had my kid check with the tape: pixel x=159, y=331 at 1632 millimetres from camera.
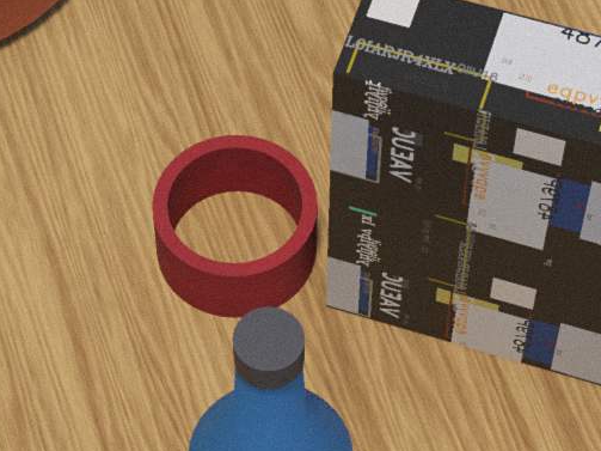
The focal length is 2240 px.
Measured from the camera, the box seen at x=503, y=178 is 1423 millimetres away.
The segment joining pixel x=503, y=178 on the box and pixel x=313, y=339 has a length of 264 millimetres.
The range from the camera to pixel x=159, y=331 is 1632 millimetres.
